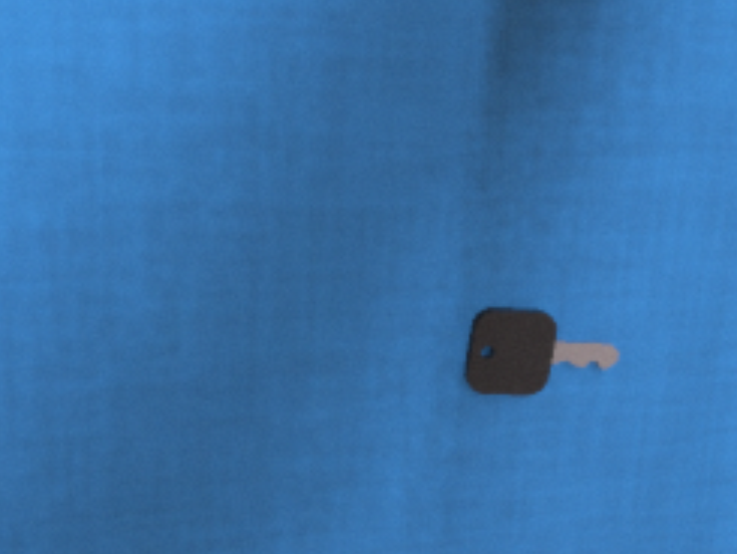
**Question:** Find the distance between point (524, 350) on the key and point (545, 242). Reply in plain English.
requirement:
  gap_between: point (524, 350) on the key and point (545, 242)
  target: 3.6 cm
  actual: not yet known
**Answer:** It's about 3.3 cm.

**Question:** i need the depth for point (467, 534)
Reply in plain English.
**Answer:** Looks like 37.3 cm.

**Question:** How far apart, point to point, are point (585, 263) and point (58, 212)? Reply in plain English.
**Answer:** approx 14.7 cm

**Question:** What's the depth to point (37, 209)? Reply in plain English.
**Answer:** About 31.5 cm.

